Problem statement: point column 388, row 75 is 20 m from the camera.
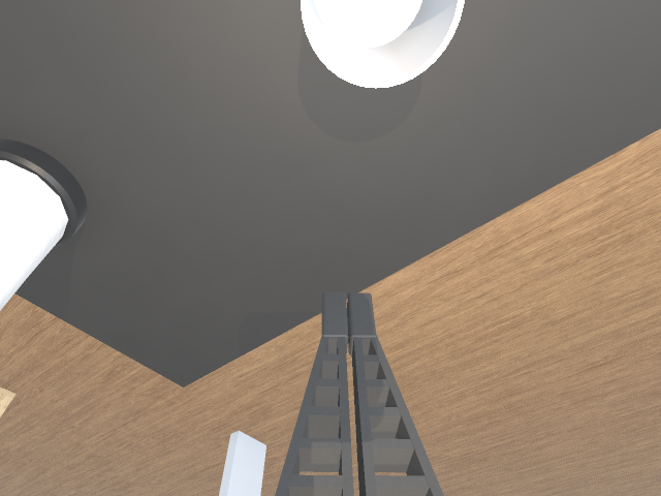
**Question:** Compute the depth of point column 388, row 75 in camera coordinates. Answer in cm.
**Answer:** 20 m can't be right. It looks like about 20 cm.

